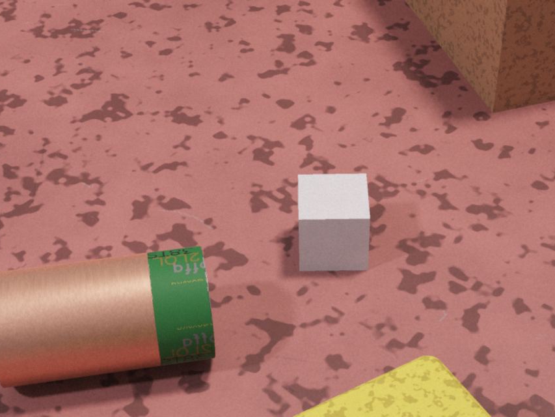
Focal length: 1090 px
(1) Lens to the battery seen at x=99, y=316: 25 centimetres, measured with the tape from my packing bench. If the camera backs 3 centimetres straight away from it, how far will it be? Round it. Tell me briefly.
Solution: That comes to 28 centimetres.
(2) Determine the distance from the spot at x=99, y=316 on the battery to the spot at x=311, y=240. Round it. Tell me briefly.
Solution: It comes to 6 centimetres.
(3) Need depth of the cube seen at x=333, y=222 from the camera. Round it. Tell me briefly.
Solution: That's 28 centimetres.
